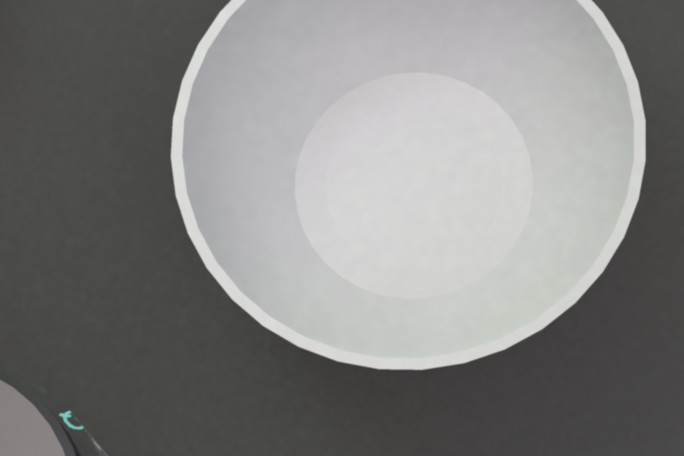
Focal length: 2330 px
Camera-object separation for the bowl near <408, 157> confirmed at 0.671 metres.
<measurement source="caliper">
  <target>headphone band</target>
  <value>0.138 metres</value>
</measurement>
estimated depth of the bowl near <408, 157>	0.671 metres
